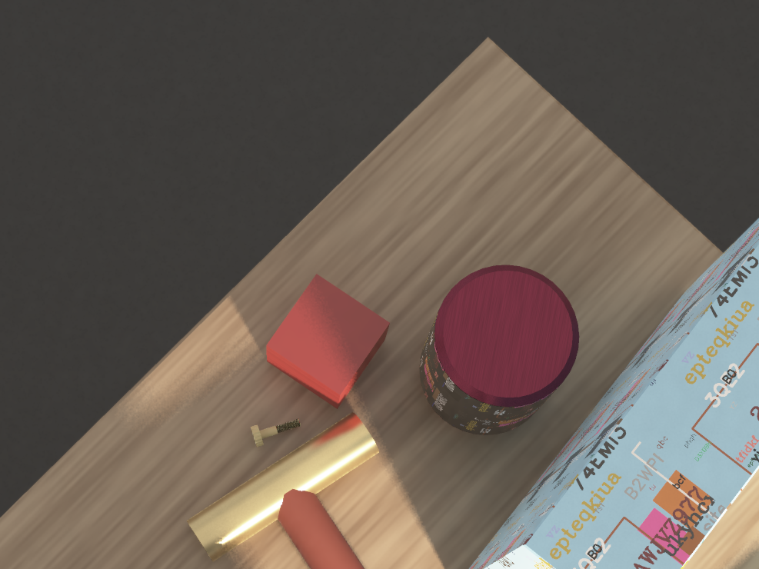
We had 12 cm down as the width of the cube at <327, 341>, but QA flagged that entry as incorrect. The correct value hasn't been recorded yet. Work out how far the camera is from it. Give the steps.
Physical span ≈ 5.1 cm
Edges: (287, 314), (365, 367)
Apparent span = √((365 - 287)² + (367 - 314)²) = 94 px
Focal length ≈ 1810 px
Distance = focal length · physical span / apparent span = 1810 · 5.1 / 94 = 98.2 cm
